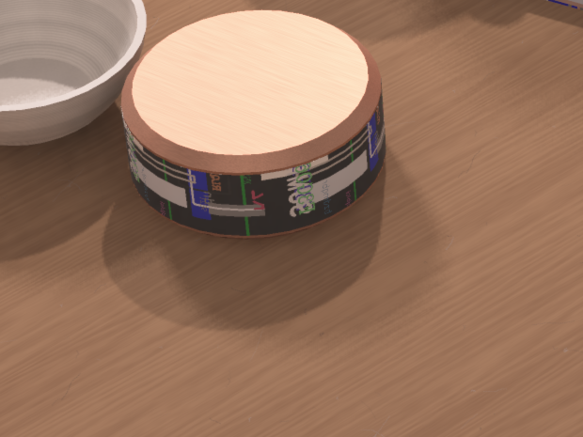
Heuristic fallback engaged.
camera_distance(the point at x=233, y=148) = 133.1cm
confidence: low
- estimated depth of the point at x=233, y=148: 105.6cm.
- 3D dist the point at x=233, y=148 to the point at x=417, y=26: 12.6cm.
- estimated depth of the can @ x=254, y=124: 106.5cm.
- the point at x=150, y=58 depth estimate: 109.6cm.
